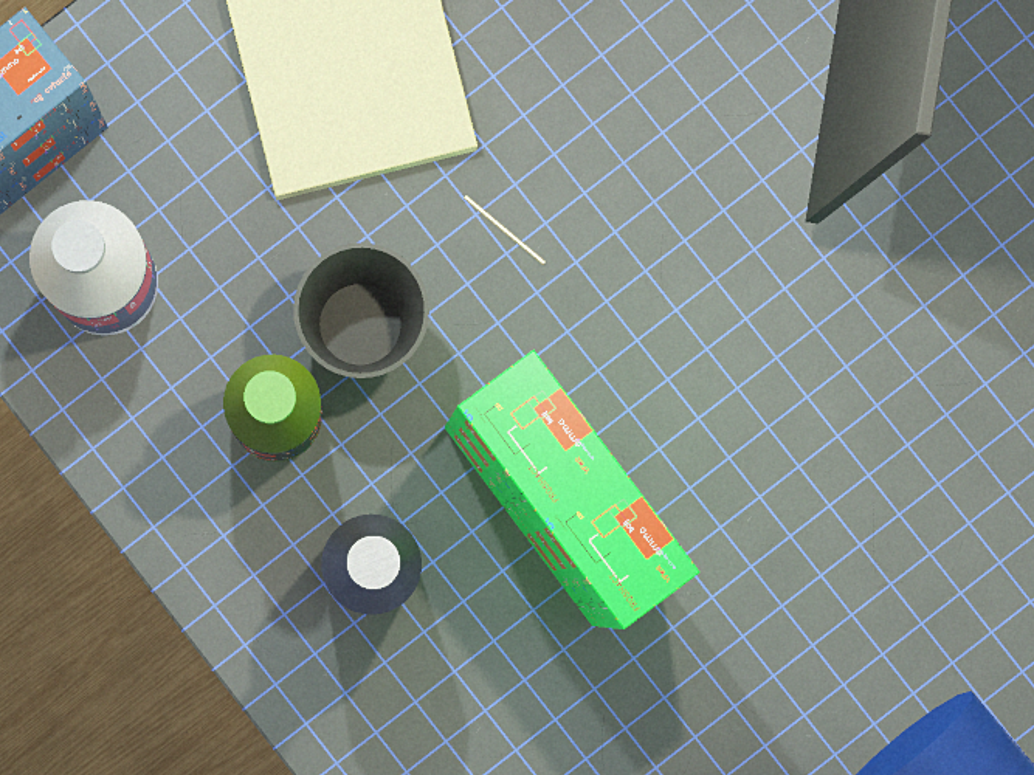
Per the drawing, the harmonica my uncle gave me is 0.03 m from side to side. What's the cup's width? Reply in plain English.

The true width of the cup is 0.08 m.

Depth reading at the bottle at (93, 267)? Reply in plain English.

The distance from the camera to the bottle at (93, 267) is 1.71 m.

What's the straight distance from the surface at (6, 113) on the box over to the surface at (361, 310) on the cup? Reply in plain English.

The segment joining the surface at (6, 113) on the box and the surface at (361, 310) on the cup has a length of 0.29 m.

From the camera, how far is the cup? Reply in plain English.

The cup sits 1.9 m from the camera.

